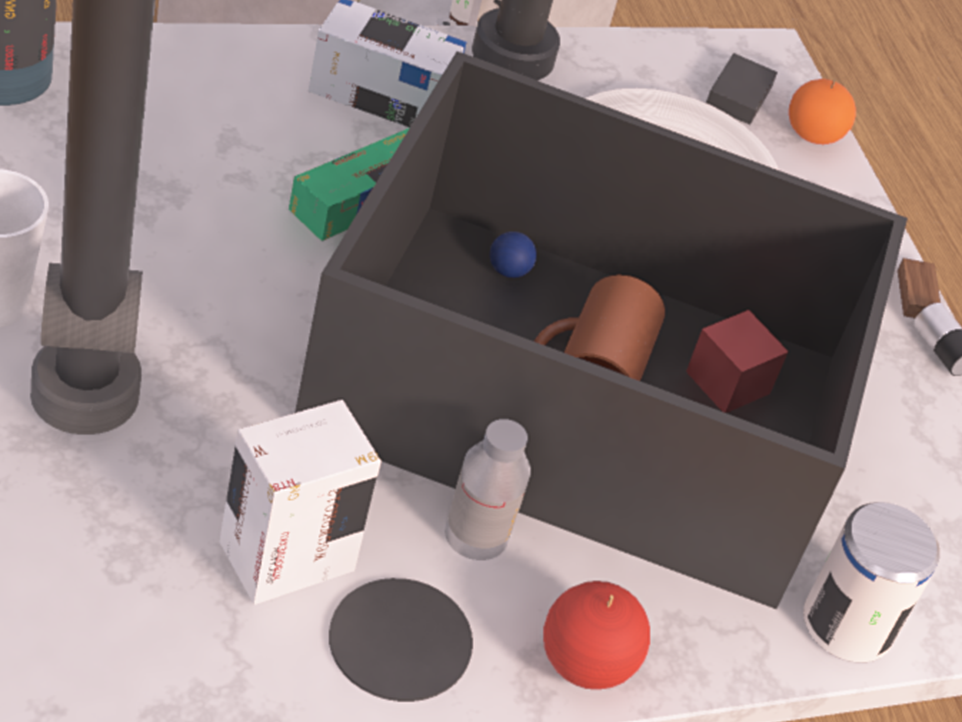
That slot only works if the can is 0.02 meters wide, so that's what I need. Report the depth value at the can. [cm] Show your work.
True size ≈ 7.2 cm
Opposite edges: (826, 560), (914, 604)
Apparent size = √((914 - 826)² + (604 - 560)²) = 98 px
Focal length ≈ 1940 px
Distance from the camera = focal length · true size / apparent size = 1940 · 7.2 / 98 = 142.5 cm
